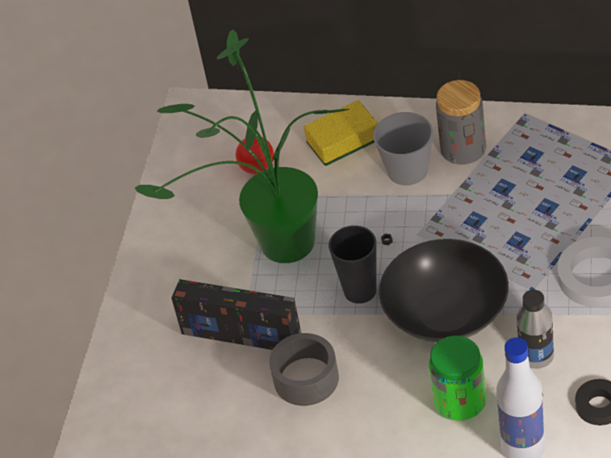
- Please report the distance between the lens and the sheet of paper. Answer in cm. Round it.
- About 301 cm.
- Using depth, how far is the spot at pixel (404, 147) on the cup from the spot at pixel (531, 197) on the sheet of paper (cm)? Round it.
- About 22 cm.
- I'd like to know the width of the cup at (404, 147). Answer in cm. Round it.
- About 8 cm.
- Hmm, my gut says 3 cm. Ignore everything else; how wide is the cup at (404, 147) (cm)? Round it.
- About 8 cm.
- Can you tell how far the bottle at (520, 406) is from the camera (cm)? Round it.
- About 260 cm.
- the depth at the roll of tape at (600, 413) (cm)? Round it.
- About 272 cm.
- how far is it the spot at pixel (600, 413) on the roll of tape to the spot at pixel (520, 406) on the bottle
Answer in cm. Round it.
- About 17 cm.
